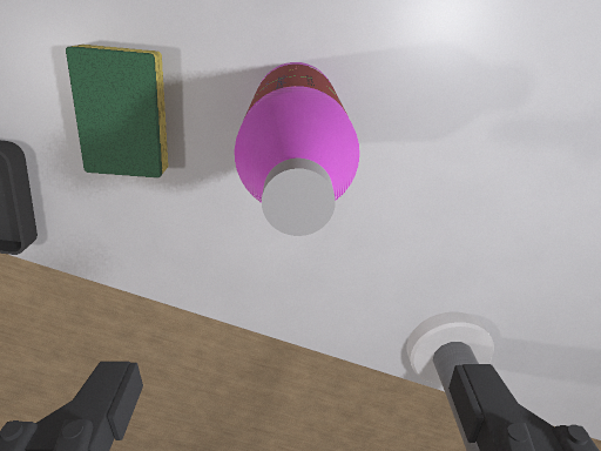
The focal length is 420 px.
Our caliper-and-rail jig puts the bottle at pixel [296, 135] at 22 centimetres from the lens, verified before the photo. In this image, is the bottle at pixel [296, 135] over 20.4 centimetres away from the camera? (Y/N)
Y

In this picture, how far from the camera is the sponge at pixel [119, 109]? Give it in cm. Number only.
37.1

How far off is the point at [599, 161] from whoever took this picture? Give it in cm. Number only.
43.1

